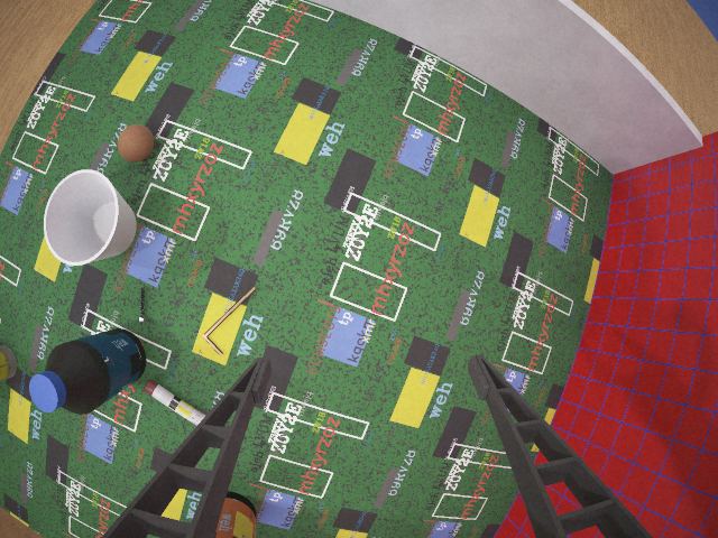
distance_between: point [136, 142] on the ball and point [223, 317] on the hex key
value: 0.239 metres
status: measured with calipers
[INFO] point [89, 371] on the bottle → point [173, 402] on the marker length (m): 0.14
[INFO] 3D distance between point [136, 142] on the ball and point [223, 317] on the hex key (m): 0.239
